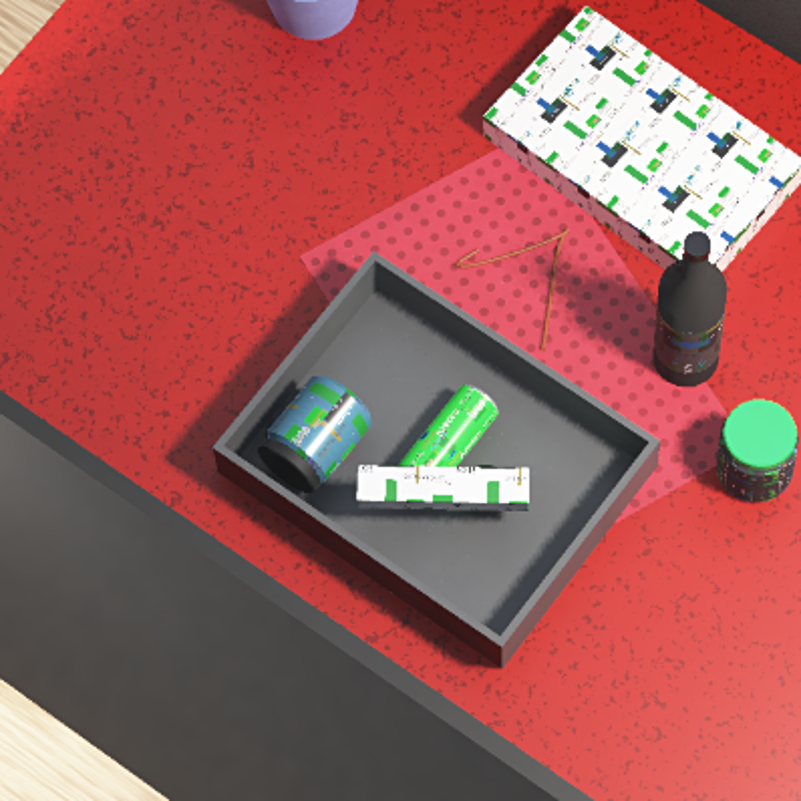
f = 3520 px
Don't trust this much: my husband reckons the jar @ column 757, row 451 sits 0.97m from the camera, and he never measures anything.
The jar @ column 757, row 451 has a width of 0.09m.
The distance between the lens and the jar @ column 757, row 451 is 3.88m.
